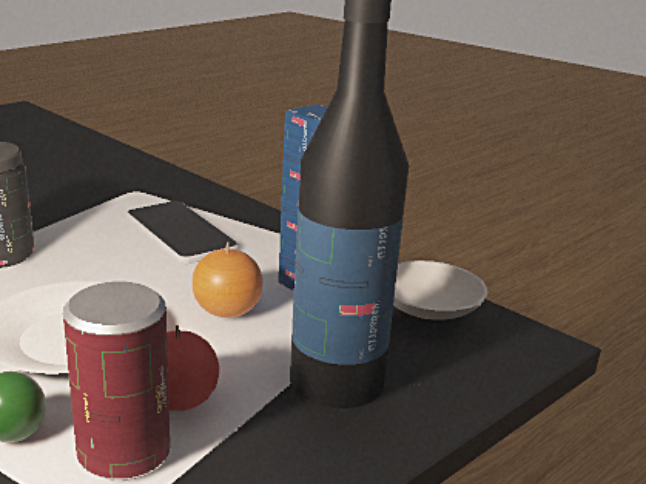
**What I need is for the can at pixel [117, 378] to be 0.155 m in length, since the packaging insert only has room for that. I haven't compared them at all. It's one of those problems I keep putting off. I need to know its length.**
0.132 m

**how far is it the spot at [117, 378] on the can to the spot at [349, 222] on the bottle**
0.188 m

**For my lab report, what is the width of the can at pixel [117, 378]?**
0.062 m

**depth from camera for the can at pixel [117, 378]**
0.501 m

